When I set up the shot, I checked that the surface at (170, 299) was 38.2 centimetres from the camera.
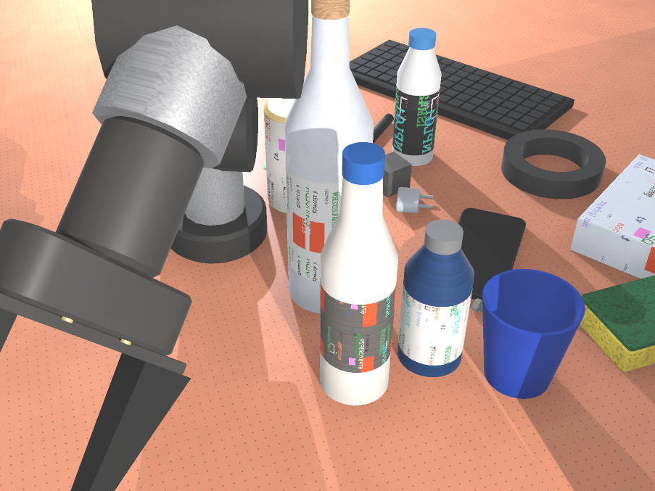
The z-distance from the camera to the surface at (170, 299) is 38.2 centimetres.
